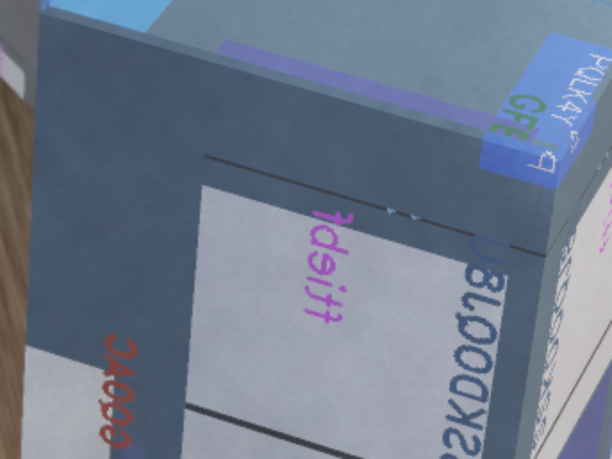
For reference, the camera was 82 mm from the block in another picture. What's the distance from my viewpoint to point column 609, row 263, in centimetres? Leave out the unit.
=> 44.2
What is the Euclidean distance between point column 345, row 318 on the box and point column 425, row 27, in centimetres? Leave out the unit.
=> 3.6
